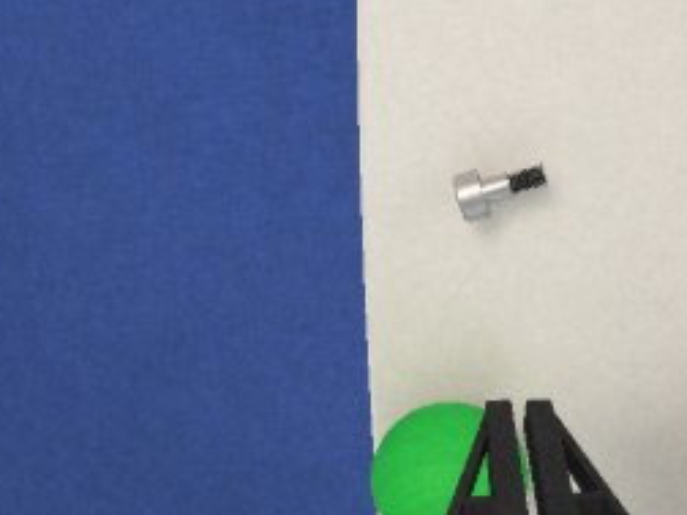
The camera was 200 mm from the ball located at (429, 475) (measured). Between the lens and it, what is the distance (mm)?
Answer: 200 mm
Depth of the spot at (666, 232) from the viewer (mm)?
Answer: 199 mm
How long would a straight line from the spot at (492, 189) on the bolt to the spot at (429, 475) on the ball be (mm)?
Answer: 93 mm
